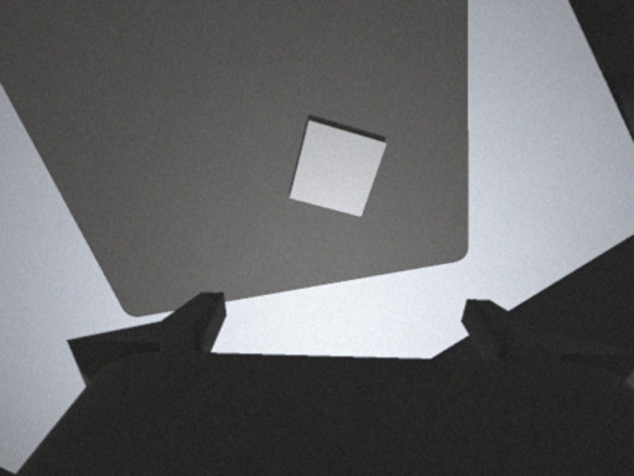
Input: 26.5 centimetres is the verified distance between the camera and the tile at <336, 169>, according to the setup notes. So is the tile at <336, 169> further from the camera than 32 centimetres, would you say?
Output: No
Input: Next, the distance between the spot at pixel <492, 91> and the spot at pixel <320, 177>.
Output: 15.4 centimetres
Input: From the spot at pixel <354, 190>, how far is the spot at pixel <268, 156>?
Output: 8 centimetres
